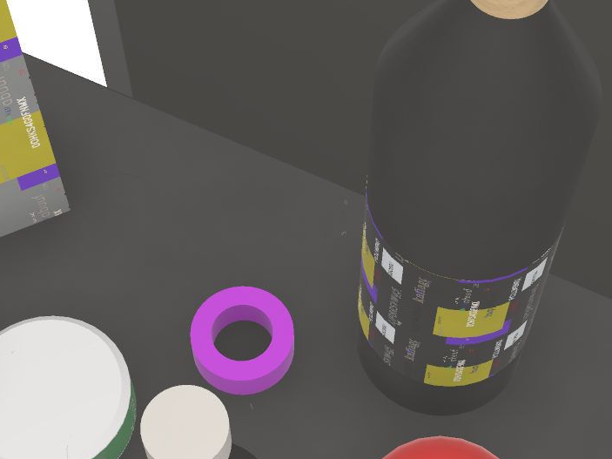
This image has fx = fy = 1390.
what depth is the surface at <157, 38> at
approx. 45.8in
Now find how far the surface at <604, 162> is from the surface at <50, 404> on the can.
approx. 19.6in
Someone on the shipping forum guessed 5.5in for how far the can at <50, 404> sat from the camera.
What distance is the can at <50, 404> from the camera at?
approx. 26.9in
